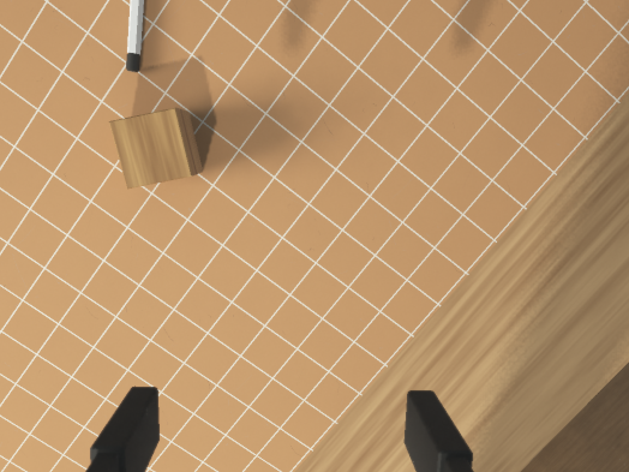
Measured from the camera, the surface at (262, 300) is 29.1 cm away.
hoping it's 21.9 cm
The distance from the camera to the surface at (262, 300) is 29.1 cm.
